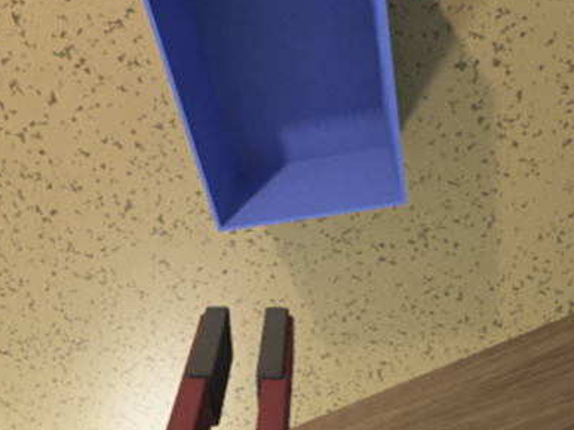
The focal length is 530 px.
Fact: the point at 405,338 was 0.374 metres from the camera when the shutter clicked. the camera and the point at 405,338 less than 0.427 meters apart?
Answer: yes
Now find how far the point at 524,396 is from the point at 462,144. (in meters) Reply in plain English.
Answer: I get 1.248 meters.
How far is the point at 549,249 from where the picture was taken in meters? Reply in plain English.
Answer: Depth: 0.329 meters.
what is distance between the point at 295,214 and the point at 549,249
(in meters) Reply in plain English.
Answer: It comes to 0.182 meters.
